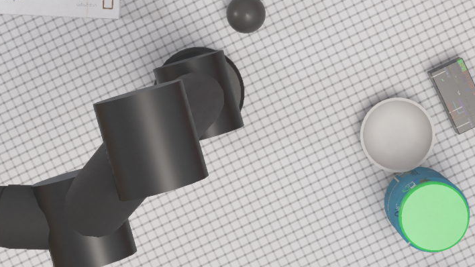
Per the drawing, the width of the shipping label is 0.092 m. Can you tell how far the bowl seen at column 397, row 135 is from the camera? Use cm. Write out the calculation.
Real size ≈ 8.0 cm
Edges: (360, 134), (435, 134)
Size in the image = 435 - 360 = 75 px
Focal length ≈ 1850 px
Depth = focal length * real size / size in the image = 1850 * 8.0 / 75 = 197.3 cm
